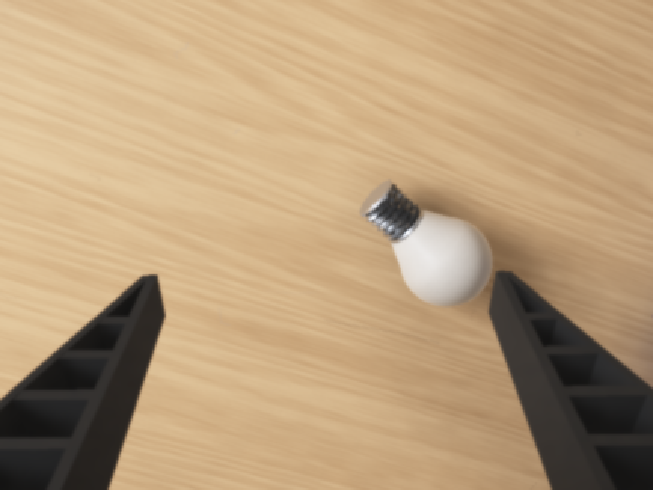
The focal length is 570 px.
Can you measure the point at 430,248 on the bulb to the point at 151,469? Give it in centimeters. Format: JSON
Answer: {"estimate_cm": 12.5}
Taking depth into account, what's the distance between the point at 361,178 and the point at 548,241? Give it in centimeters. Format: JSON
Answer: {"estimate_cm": 6.8}
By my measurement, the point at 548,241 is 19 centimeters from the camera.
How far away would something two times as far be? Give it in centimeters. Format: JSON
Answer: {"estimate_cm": 38}
